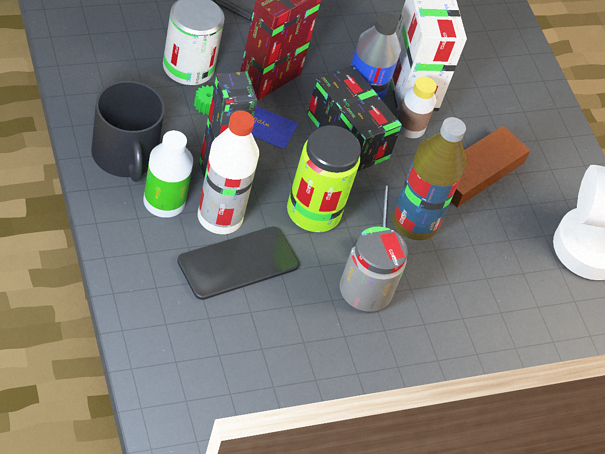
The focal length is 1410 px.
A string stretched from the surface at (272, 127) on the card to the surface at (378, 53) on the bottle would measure 0.6 feet.
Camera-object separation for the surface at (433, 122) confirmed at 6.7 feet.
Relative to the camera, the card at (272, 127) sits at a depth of 6.5 feet.
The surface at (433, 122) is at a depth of 6.7 feet.
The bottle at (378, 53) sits 6.4 feet from the camera.
